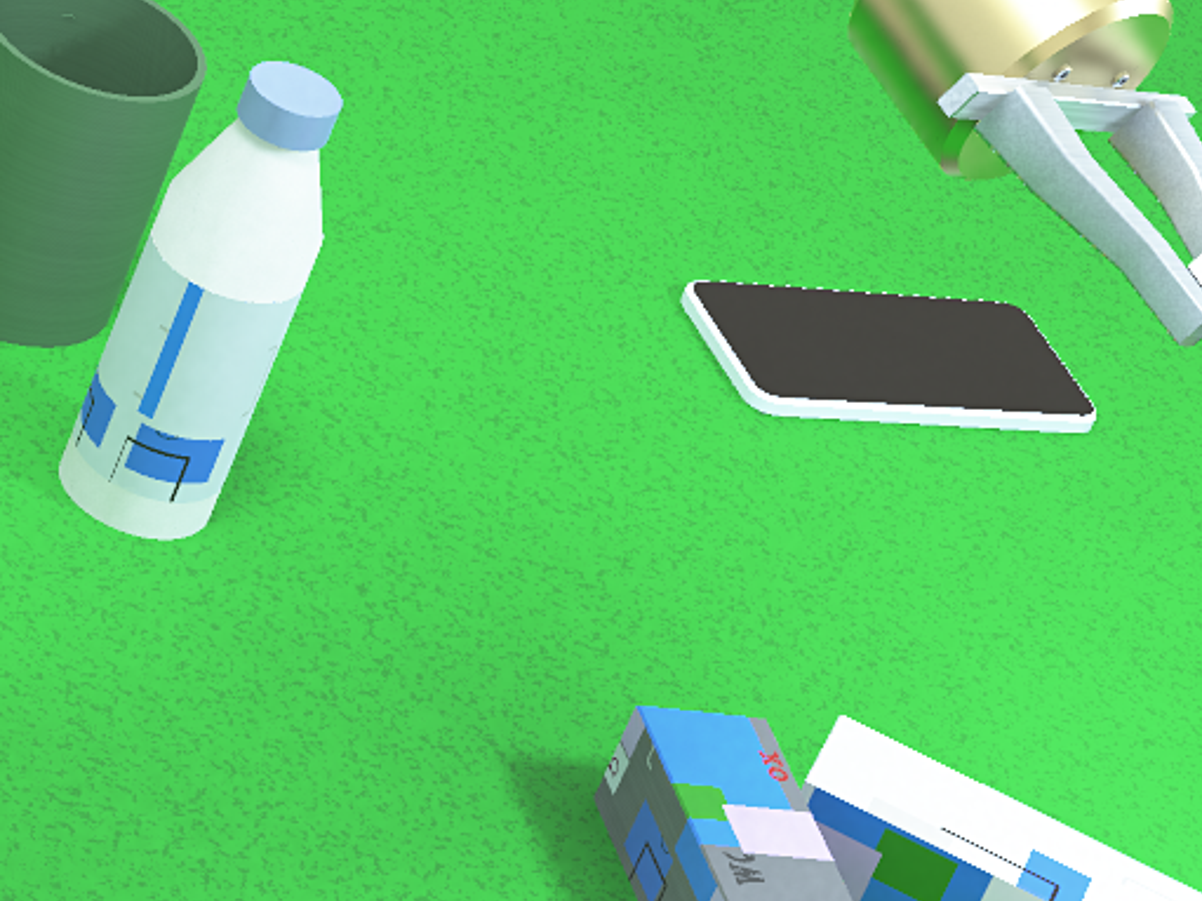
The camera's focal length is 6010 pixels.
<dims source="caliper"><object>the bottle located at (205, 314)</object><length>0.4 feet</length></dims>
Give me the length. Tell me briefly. It's 0.4 feet, as stated.
